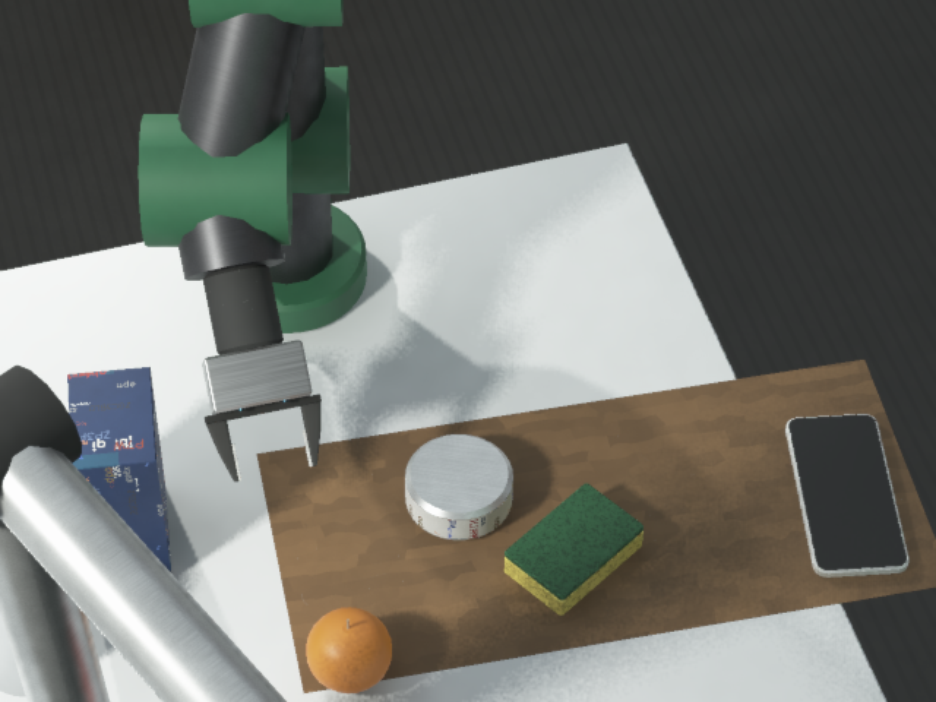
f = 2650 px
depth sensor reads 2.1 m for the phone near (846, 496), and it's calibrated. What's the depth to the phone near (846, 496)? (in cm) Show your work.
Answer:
Distance ≈ 210.0 cm, as given
There's nothing to calculate: the depth is 210.0 cm.
